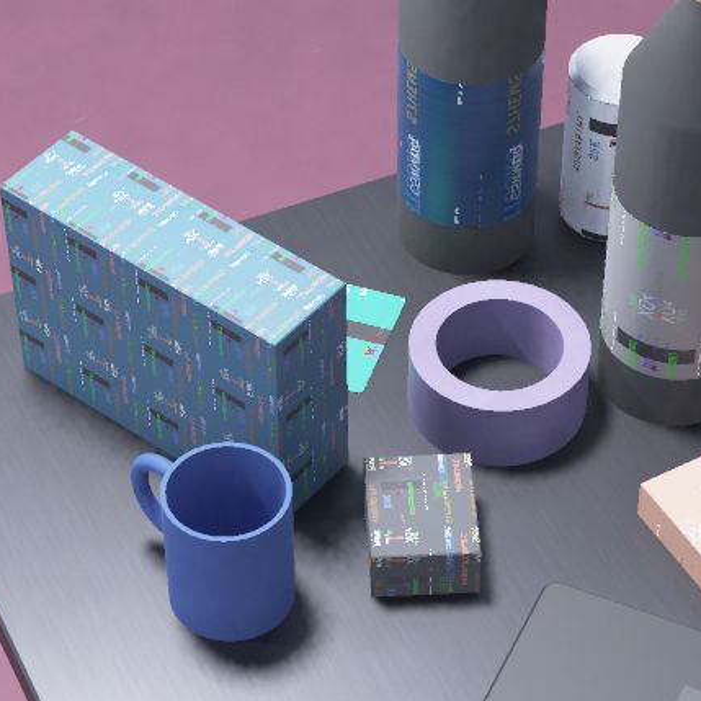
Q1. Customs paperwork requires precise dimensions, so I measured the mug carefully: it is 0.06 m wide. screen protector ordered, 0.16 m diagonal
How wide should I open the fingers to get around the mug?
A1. 0.06 m

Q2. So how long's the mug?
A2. Roughly 0.1 m

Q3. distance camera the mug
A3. Roughly 1.3 m

